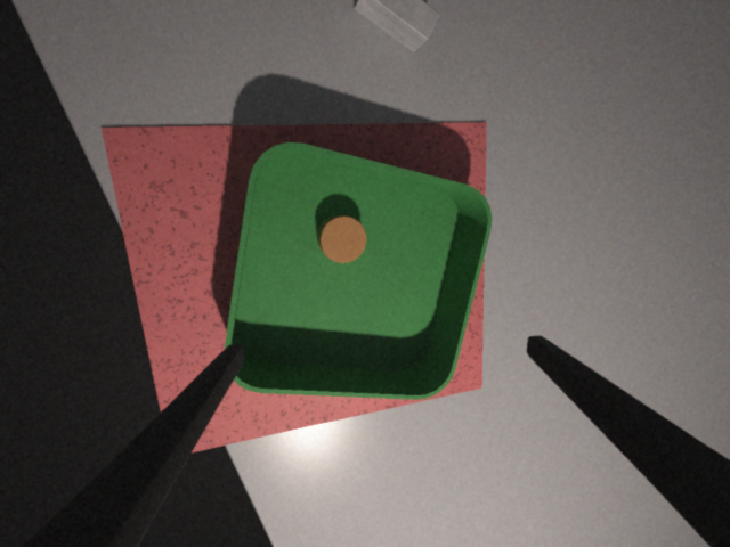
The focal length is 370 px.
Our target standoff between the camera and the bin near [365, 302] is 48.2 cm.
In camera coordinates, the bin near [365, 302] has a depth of 42.1 cm.
